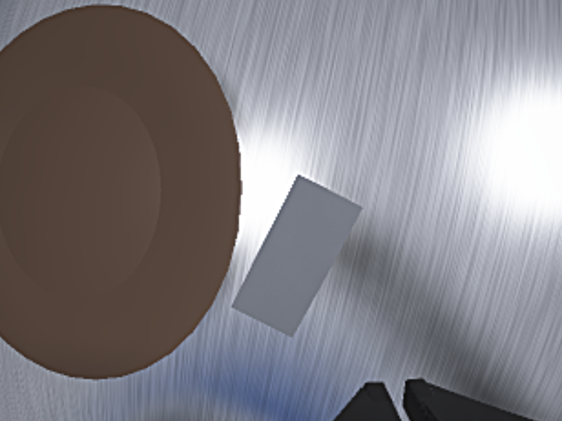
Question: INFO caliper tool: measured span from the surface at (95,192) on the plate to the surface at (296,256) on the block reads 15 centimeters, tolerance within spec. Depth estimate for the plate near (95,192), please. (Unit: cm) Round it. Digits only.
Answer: 24

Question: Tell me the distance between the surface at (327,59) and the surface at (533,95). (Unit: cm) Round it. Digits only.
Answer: 15

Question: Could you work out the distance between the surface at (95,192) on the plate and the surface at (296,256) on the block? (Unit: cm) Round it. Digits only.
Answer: 15

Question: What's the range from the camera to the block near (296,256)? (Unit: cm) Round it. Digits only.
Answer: 20

